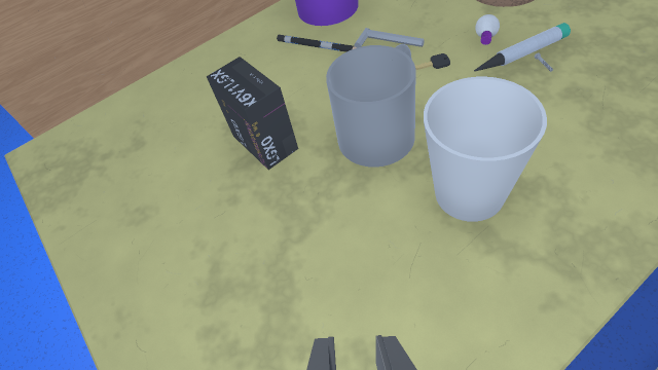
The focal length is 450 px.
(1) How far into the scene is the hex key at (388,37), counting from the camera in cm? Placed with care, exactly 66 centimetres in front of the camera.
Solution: Depth: 66 centimetres.
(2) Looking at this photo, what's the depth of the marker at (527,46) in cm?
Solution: It's 59.1 centimetres away.
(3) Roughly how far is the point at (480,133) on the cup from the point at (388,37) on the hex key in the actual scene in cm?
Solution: 26.2 centimetres
